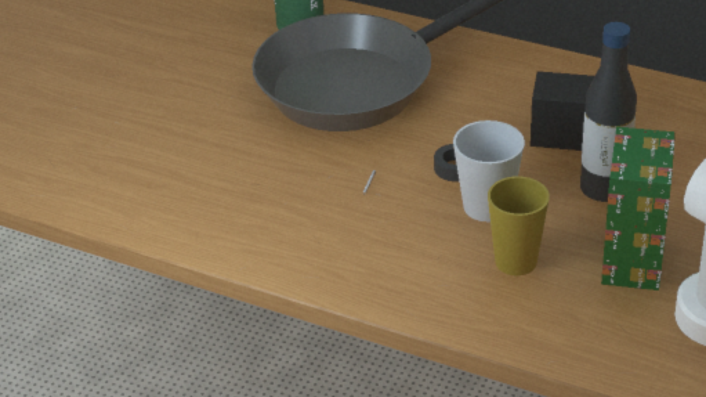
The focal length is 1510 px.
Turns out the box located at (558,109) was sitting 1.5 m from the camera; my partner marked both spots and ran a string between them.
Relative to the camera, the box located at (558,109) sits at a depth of 1.5 m.
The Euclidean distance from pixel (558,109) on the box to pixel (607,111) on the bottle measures 0.11 m.
